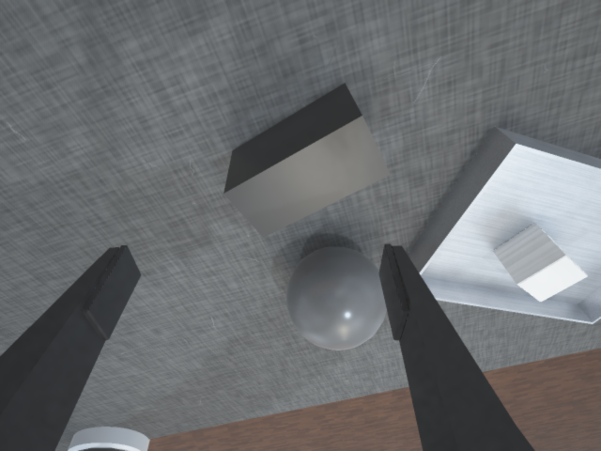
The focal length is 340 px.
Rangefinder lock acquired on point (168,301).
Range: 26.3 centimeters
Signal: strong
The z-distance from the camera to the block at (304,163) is 14.5 centimeters.
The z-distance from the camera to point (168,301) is 26.3 centimeters.
